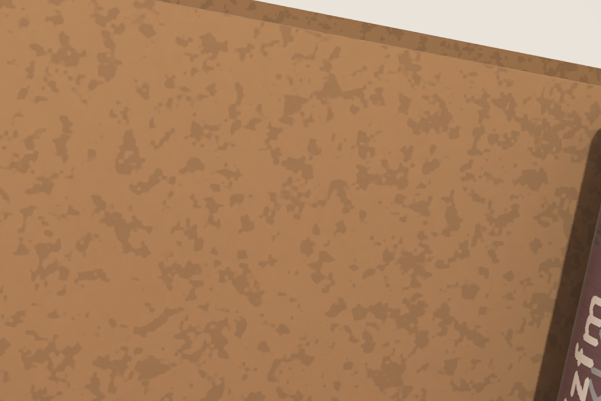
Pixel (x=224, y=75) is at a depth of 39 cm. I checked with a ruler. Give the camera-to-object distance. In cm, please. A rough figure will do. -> 39 cm
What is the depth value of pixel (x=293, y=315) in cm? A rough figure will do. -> 41 cm
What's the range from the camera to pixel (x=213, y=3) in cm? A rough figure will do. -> 65 cm
